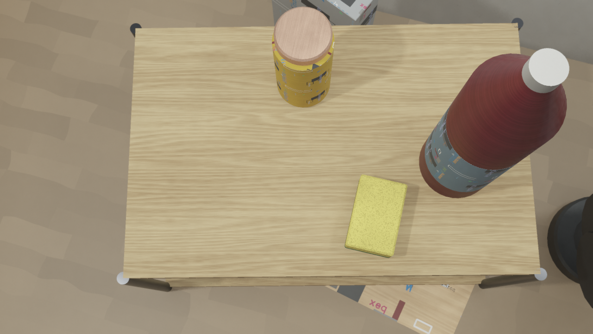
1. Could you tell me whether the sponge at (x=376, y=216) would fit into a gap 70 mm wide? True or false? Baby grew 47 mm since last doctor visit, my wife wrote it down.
true
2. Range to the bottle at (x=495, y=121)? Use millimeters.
~536 mm
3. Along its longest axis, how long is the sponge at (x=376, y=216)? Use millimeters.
~87 mm
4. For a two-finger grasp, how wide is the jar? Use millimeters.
~63 mm
